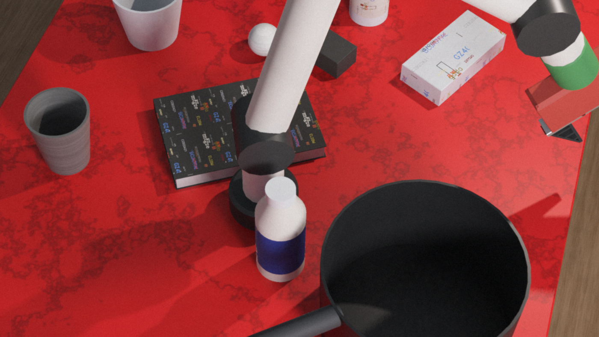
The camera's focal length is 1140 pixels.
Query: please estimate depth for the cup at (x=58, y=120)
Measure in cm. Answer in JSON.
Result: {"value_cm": 127.5}
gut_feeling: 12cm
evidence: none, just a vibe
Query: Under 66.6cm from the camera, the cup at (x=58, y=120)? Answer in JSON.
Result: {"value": false}
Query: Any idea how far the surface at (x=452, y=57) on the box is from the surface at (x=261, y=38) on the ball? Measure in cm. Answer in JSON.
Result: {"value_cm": 22.8}
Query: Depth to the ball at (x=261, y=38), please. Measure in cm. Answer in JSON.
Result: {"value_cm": 135.4}
